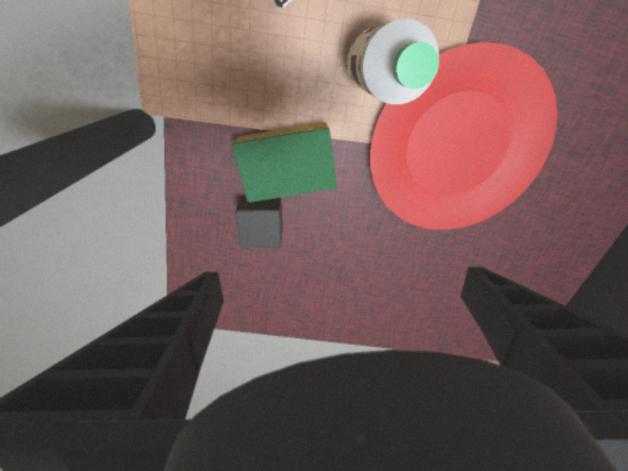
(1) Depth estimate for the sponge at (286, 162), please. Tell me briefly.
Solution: Estimated at 0.372 m.
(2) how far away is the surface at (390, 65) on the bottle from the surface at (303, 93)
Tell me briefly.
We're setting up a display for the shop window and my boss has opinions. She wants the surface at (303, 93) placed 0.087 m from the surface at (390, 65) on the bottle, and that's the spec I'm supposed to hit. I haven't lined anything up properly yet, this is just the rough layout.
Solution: ~0.146 m
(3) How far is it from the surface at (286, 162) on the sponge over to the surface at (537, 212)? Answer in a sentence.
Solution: It comes to 0.367 m.
